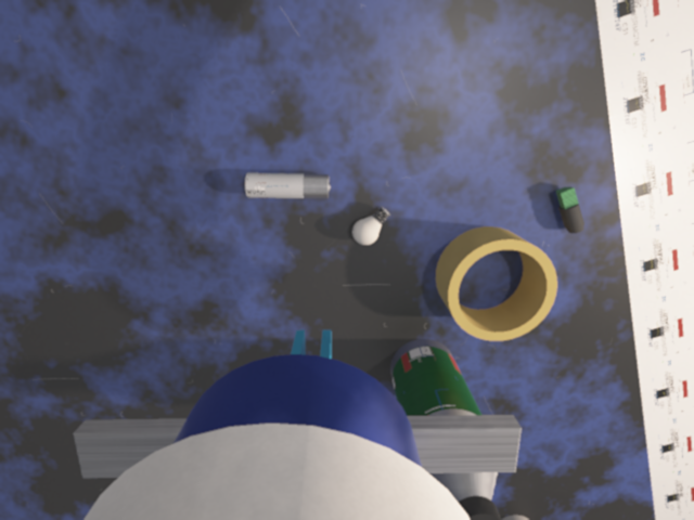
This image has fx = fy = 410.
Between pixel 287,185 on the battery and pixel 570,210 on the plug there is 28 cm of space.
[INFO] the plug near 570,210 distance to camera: 40.9 cm
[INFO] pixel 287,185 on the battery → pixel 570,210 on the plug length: 28 cm
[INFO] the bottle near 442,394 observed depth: 37.2 cm
